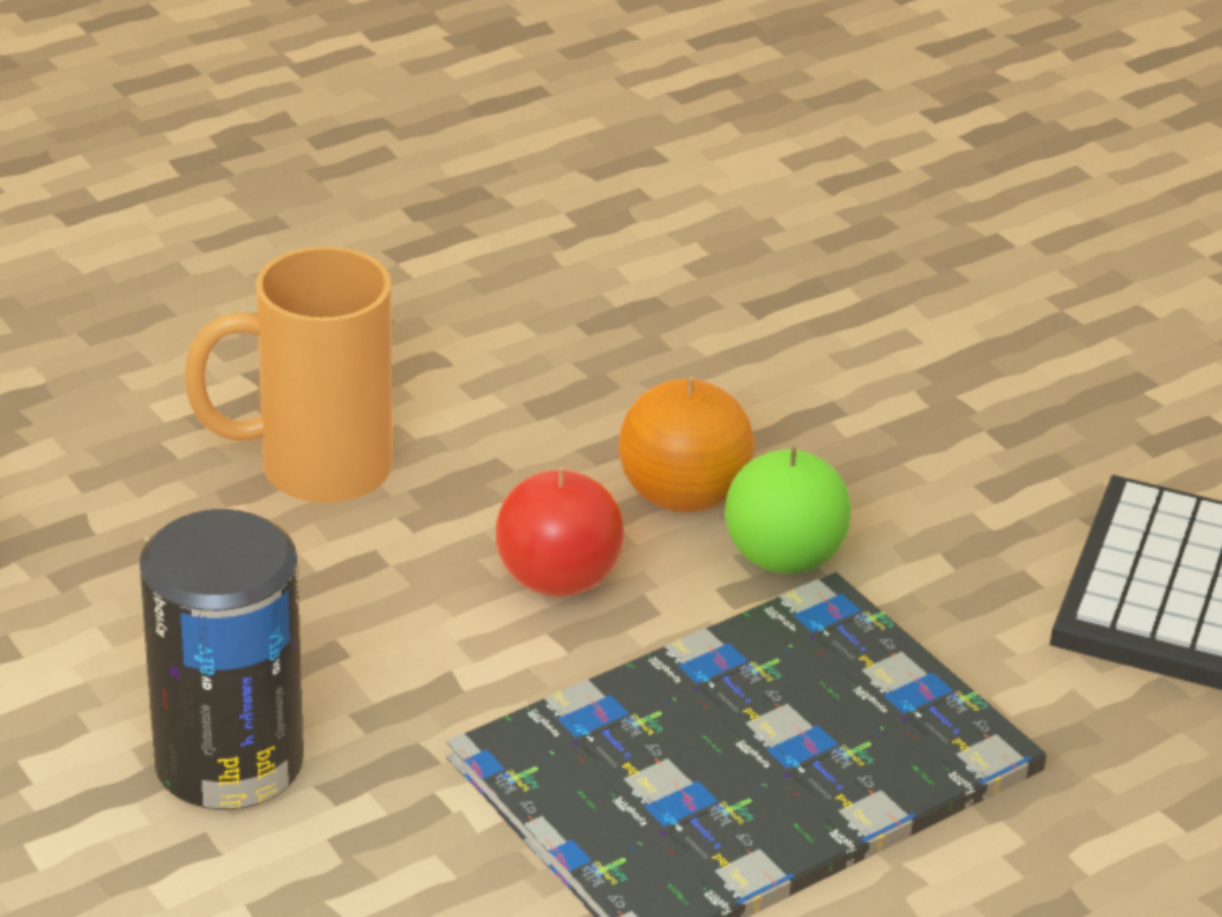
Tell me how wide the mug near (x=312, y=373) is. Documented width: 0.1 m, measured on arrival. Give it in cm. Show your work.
Actual span ~ 10.0 cm, as given
Answer: 10.0 cm
